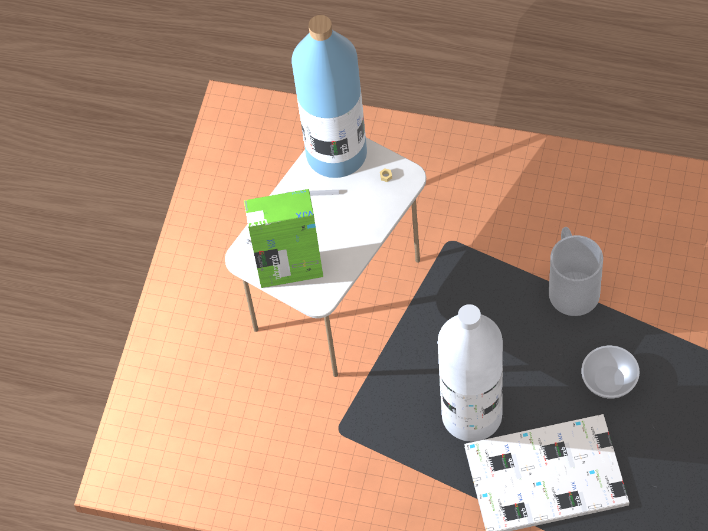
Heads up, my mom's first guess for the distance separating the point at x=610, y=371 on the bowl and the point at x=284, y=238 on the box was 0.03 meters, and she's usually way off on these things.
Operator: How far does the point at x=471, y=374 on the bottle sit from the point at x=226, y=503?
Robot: 0.43 meters
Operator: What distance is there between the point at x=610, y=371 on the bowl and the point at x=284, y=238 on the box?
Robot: 0.57 meters
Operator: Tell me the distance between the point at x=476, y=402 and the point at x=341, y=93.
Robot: 0.47 meters
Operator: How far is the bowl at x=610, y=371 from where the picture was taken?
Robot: 3.02 meters
